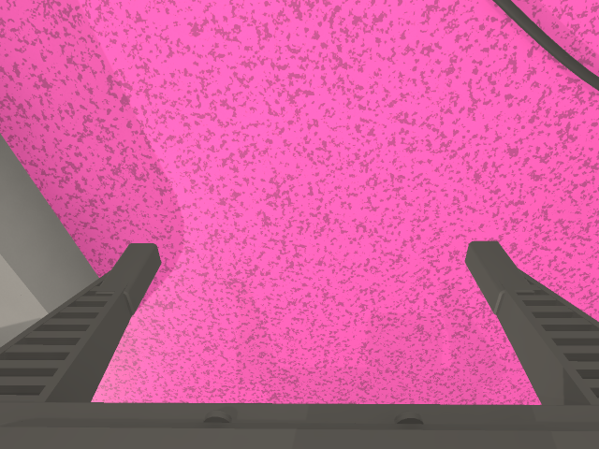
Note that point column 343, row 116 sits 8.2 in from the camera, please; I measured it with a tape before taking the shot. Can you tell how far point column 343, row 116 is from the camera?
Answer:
8.2 in
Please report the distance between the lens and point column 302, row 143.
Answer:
approx. 8.5 in
